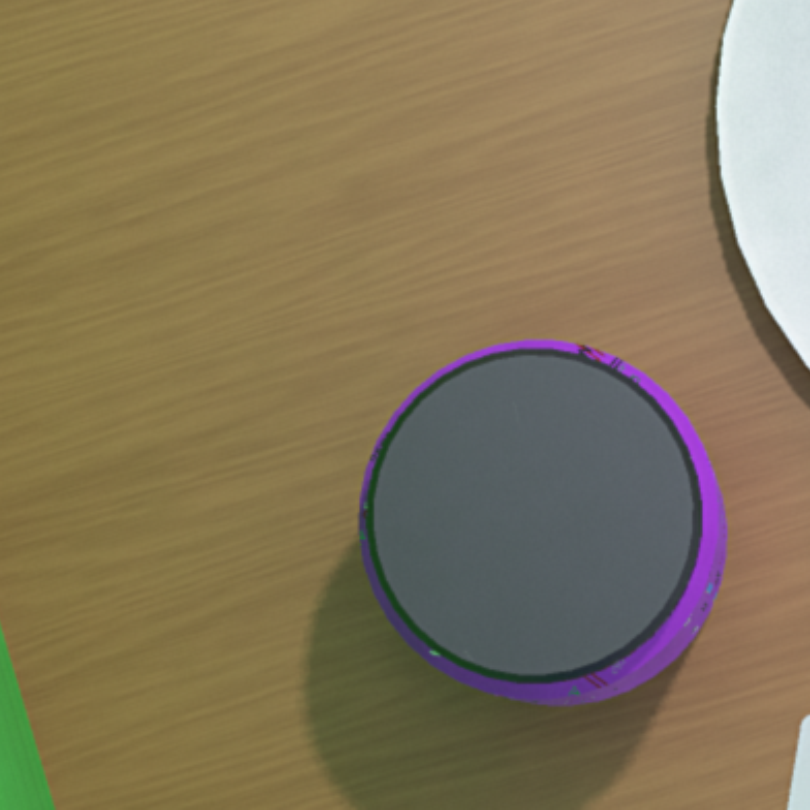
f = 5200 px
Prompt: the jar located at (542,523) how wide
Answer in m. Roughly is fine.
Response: 0.1 m, roughly.

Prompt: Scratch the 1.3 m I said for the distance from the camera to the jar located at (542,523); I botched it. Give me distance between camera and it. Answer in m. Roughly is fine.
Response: 1.2 m.

